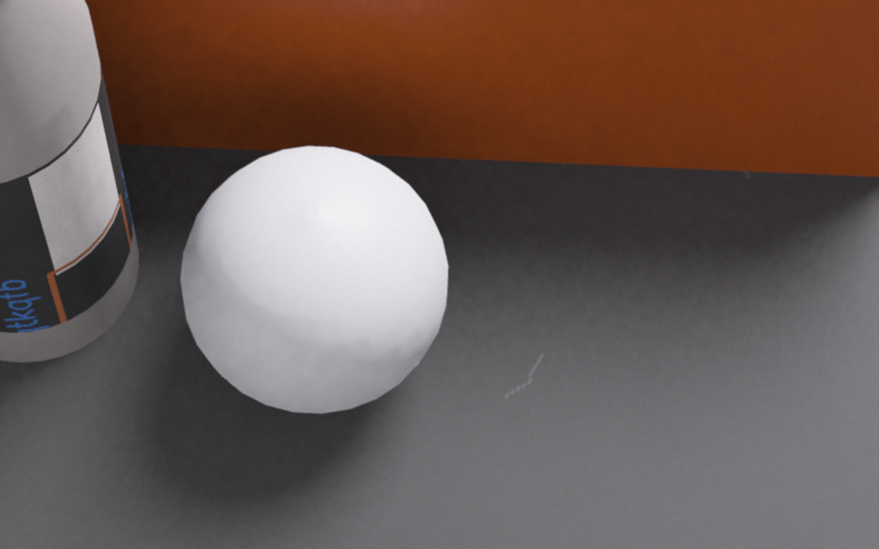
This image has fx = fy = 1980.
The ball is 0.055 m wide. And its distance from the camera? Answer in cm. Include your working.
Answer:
Physical span ≈ 5.5 cm (as stated)
Endpoints: (181, 273), (446, 286)
Apparent span = sqrt((446 - 181)^2 + (286 - 273)^2) = 265 px
Distance from the camera = focal length * physical span / apparent span = 1980 * 5.5 / 265 = 41.1 cm
